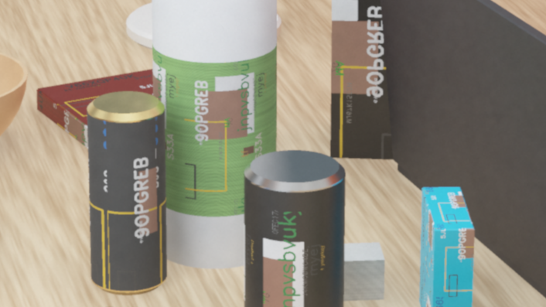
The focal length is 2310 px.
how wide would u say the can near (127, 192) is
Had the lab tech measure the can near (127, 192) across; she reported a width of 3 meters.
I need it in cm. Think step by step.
3 meters can't be right, so I'll go by the picture.
Depth ≈ 158.7 cm
Edge pixels: (88, 194), (165, 192)
Span in the image = √((165 − 88)² + (194 − 192)²) = 77 px
Actual span = depth × span in the image ÷ focal length = 158.7 × 77 ÷ 2310 = 5.3 cm
